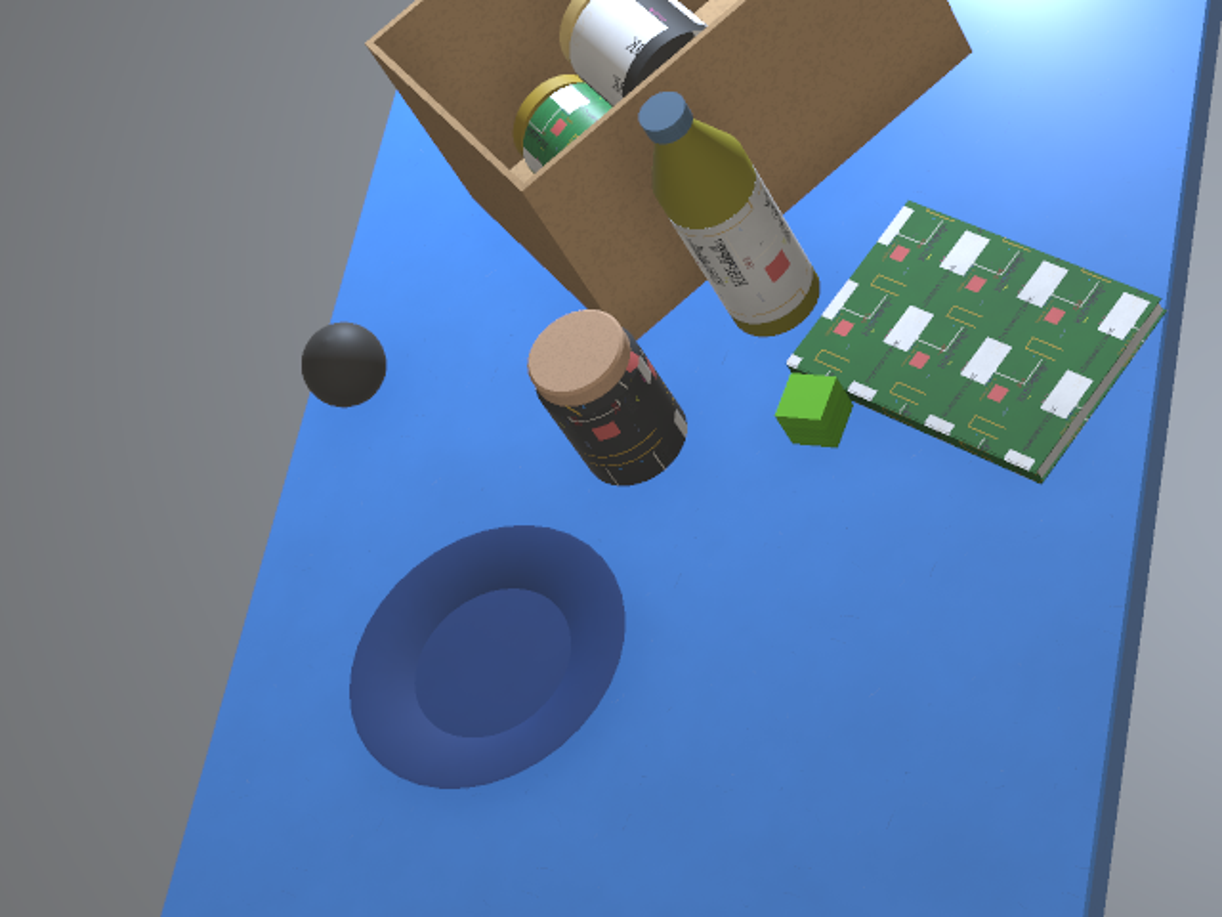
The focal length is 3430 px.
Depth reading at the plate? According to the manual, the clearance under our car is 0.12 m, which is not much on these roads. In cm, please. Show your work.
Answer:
True size ≈ 18.6 cm
Endpoints: (381, 763), (594, 550)
Size in the image = √((594 − 381)² + (763 − 550)²) = 301 px
Depth = focal length × true size ÷ size in the image = 3430 × 18.6 ÷ 301 = 212.0 cm
